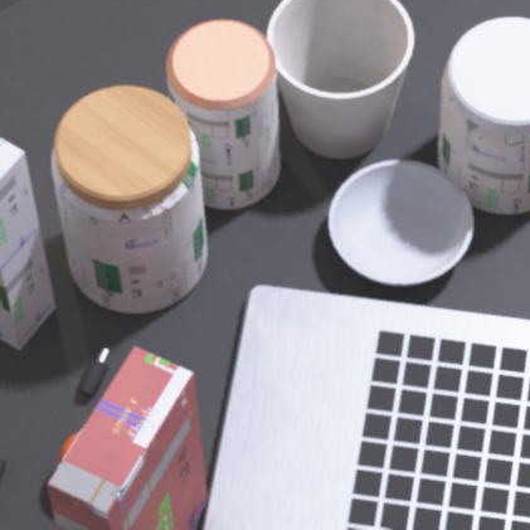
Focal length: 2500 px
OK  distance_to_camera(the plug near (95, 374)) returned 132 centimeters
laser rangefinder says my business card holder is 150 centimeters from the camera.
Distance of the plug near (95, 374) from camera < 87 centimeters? no
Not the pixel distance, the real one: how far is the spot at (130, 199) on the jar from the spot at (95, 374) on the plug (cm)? 12
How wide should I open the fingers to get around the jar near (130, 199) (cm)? 7
